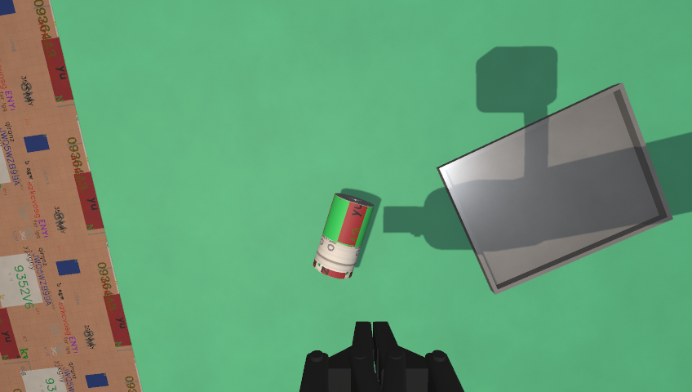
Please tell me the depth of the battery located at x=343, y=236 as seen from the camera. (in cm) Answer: About 26.2 centimeters.
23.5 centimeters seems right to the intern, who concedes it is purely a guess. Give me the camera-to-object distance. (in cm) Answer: Approximately 26.2 centimeters.
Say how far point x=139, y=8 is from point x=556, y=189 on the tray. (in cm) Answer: Approximately 36.6 centimeters.
